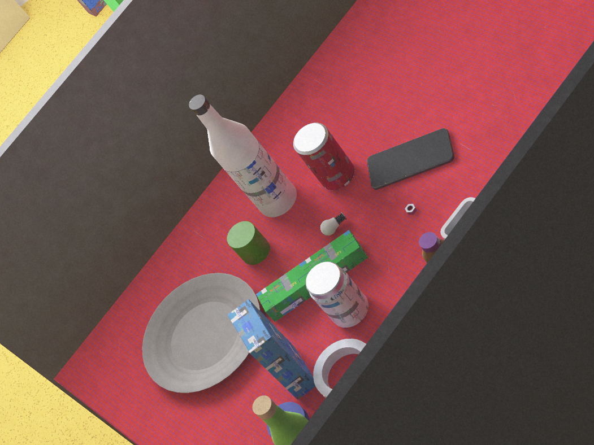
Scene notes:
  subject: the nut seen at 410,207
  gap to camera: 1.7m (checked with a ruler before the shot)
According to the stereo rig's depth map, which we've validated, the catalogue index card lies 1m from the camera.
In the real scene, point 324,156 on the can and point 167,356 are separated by 0.3m, point to point.
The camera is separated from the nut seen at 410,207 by 1.7m.
